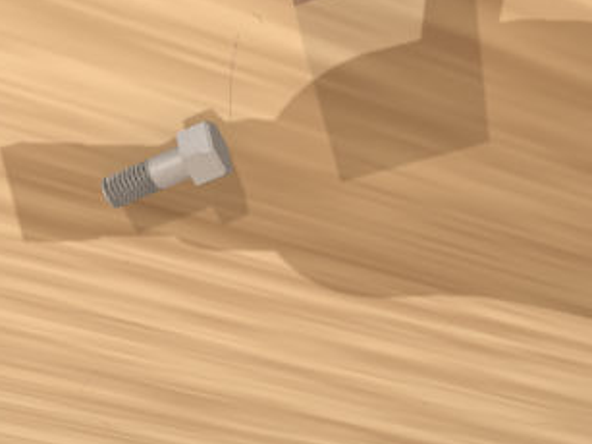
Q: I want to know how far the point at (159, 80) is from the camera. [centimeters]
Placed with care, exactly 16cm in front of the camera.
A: 16
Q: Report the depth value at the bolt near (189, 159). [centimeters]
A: 15.7
